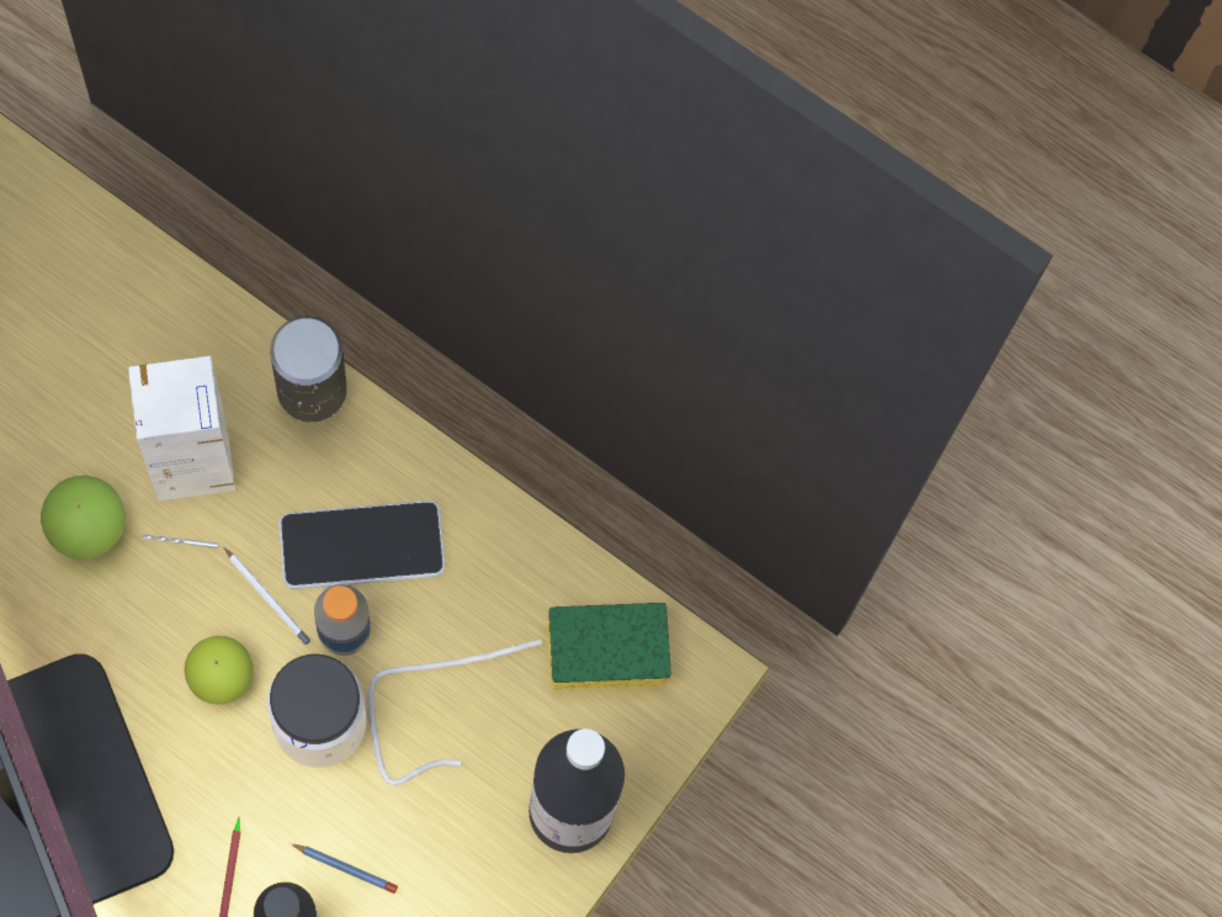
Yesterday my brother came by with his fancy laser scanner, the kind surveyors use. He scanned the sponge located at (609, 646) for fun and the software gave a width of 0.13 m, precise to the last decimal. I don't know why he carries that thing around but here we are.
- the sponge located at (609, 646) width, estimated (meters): 0.13
